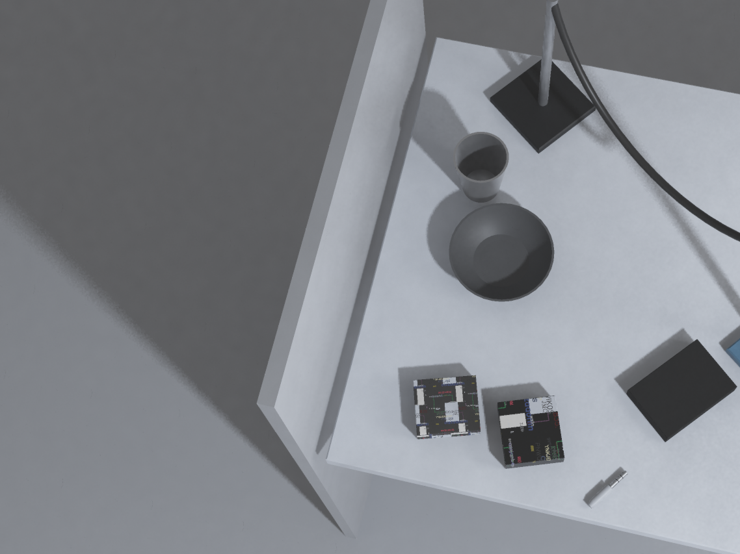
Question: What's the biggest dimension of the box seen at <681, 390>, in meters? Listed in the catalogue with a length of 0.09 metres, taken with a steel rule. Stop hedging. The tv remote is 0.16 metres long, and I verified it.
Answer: 0.09

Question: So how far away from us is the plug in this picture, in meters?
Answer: 1.29

